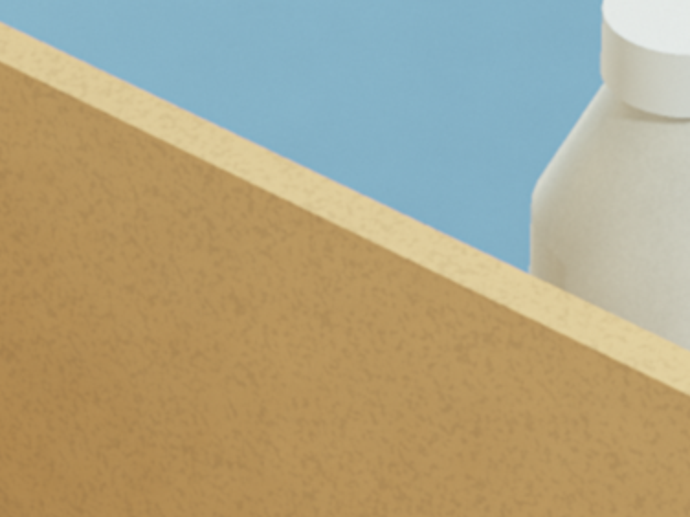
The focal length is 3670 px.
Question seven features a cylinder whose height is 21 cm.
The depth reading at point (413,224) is 62.7 cm.
